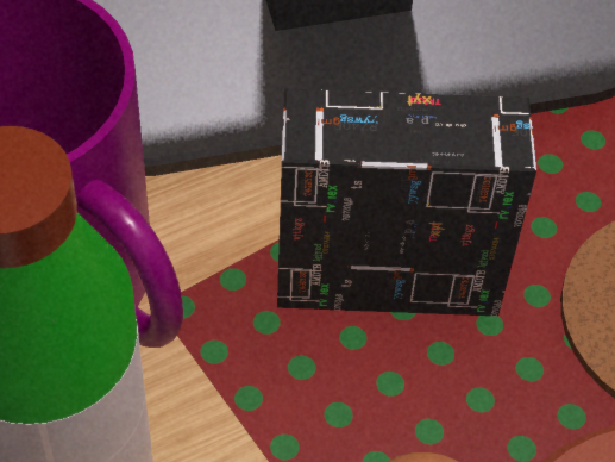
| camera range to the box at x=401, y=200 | 43 cm |
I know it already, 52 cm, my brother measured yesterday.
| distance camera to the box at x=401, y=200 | 52 cm |
